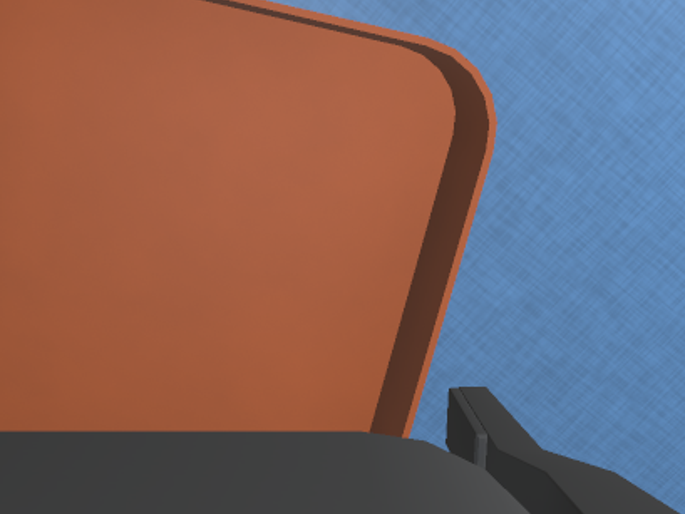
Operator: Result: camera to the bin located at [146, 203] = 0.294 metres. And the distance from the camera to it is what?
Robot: The camera is 0.294 metres from the bin located at [146, 203].
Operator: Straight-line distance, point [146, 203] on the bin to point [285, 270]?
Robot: I get 0.063 metres.
